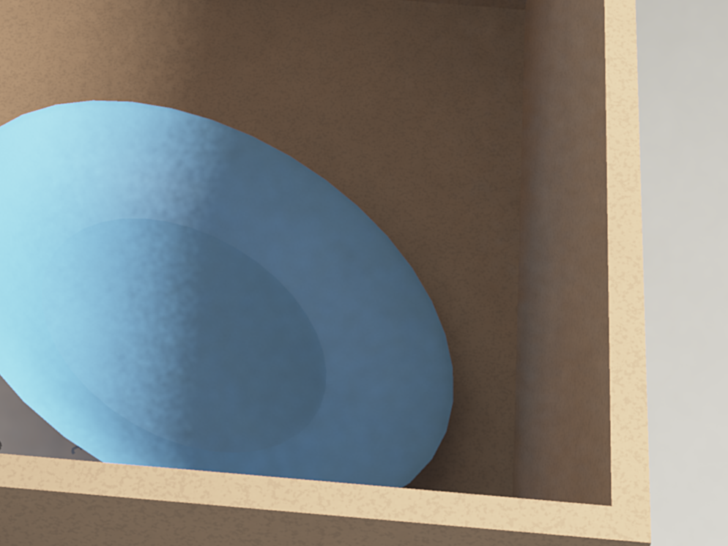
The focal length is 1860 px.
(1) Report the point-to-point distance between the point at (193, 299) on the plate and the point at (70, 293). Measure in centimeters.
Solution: 4.6 cm
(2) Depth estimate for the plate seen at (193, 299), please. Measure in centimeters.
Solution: 63.5 cm
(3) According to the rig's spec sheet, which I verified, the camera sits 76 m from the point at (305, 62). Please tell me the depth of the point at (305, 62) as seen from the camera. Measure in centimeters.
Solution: I think there's been a mix-up: it looks like 75.7 cm, not 76 m.
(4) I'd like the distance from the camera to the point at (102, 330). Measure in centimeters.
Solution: 60.5 cm
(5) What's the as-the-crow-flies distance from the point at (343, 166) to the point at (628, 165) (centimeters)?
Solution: 30 cm
